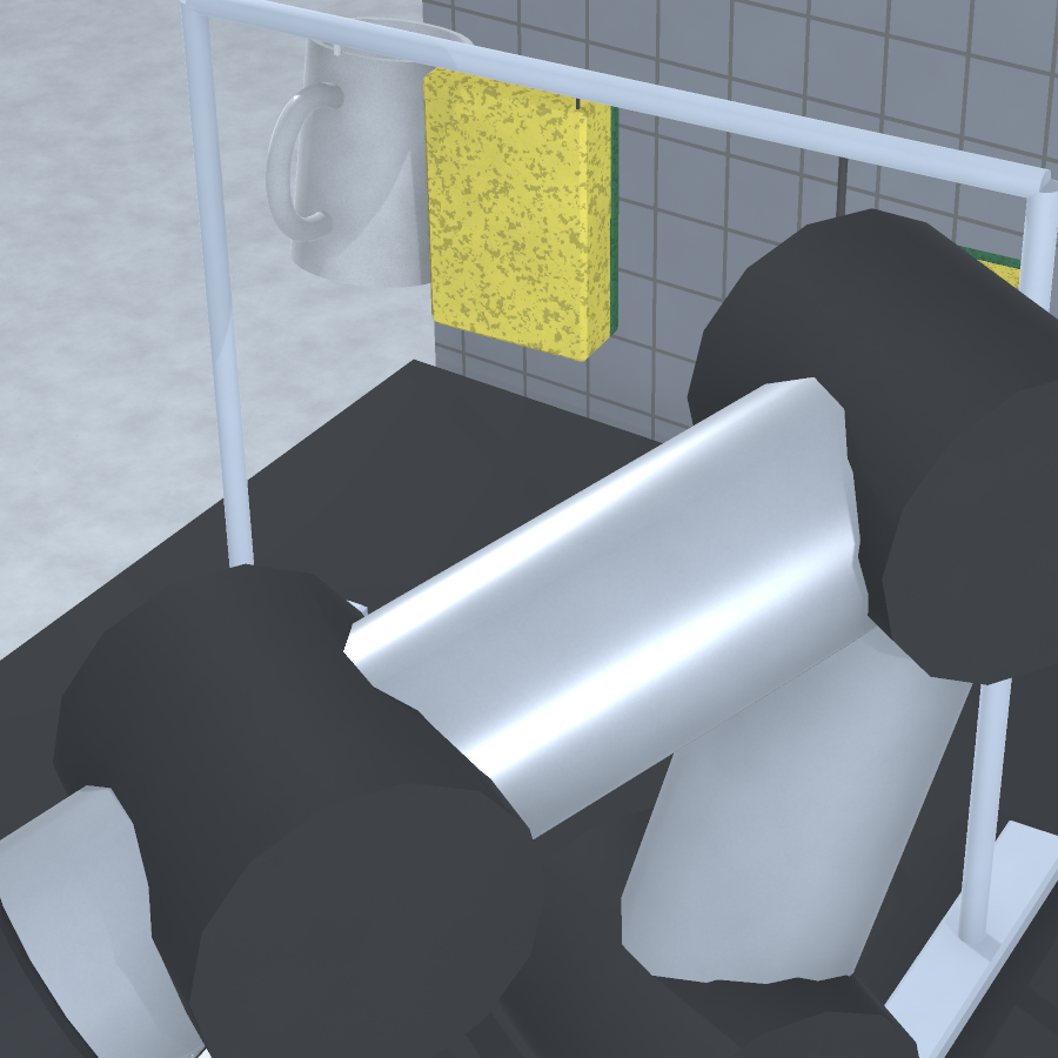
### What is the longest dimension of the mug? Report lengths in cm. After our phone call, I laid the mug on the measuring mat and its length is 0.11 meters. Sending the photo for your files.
11 cm

